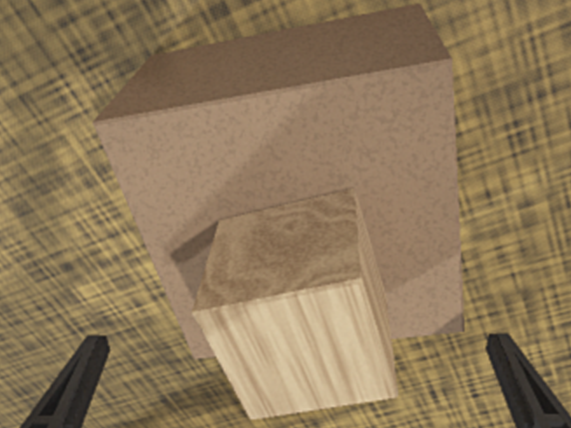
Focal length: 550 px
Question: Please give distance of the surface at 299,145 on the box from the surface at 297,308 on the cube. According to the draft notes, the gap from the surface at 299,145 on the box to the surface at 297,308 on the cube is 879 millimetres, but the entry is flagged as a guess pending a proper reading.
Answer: around 43 millimetres

